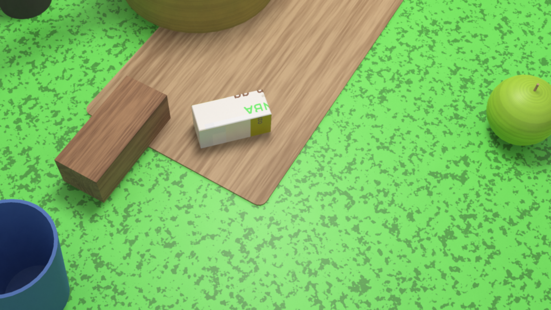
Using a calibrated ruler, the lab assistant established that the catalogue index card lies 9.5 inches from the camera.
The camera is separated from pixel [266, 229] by 27.1 inches.
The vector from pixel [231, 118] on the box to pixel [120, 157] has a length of 4.5 inches.
